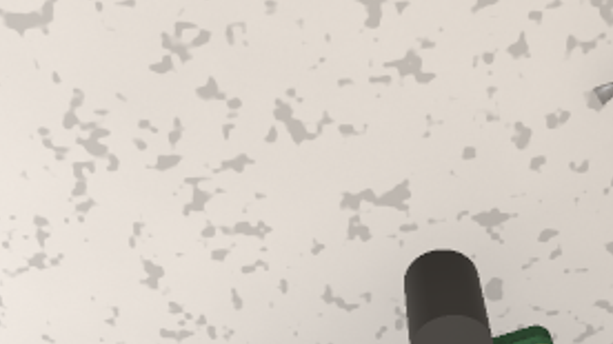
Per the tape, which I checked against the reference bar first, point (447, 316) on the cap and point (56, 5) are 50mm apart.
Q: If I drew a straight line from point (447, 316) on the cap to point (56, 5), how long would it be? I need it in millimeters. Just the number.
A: 50
